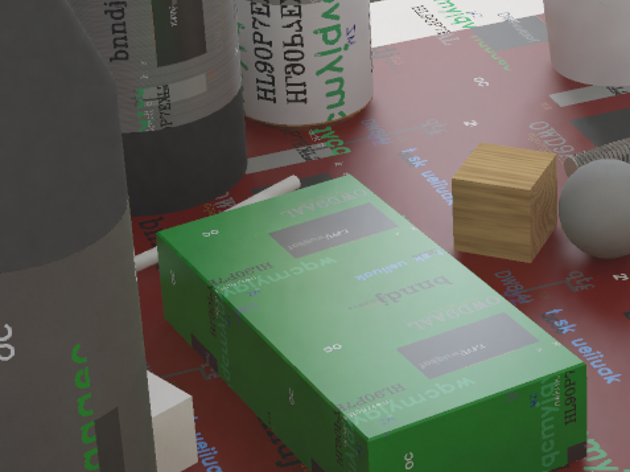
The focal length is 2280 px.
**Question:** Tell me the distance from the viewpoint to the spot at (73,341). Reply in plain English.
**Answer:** The camera is 25.6 inches from the spot at (73,341).

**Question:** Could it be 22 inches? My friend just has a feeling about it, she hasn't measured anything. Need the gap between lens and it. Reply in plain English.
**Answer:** Roughly 25.6 inches.

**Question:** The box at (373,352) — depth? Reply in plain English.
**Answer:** About 31.2 inches.

